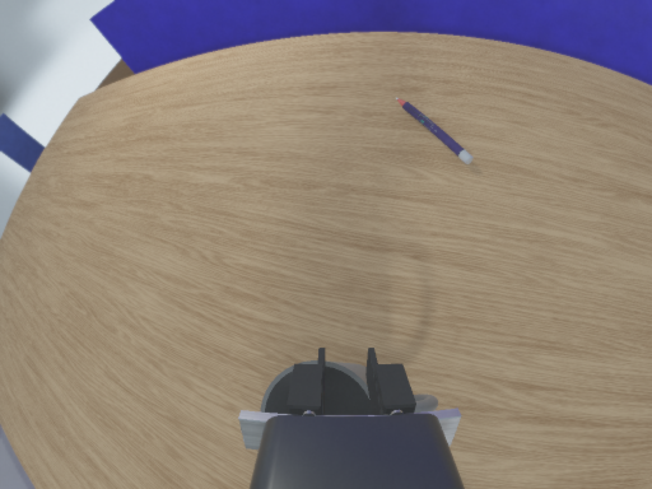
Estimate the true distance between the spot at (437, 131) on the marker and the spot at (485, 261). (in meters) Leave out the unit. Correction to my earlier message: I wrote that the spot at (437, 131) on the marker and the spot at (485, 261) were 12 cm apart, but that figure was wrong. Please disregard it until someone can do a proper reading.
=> 0.157
